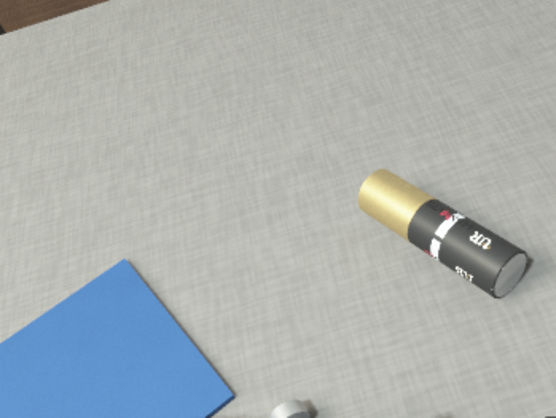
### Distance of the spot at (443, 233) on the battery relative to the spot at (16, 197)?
about 20.7 centimetres

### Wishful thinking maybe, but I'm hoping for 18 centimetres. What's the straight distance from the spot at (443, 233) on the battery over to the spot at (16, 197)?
about 20.7 centimetres

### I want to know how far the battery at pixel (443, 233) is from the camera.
about 21.7 centimetres

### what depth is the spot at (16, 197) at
about 32.8 centimetres

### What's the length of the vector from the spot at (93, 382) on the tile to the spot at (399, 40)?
about 21 centimetres

